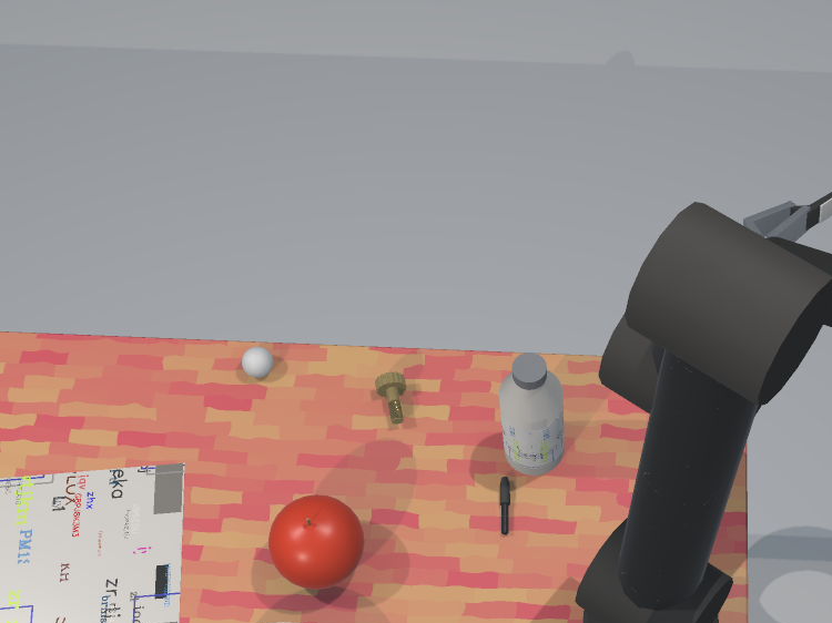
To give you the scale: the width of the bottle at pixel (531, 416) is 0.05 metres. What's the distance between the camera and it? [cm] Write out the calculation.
Real span ≈ 5.0 cm (given)
Endpoints: (501, 414), (563, 413)
Apparent span = √((563 − 501)² + (414 − 413)²) = 62 px
Focal length ≈ 1460 px
Depth = focal length × real span ÷ apparent span = 1460 × 5.0 ÷ 62 = 117.7 cm
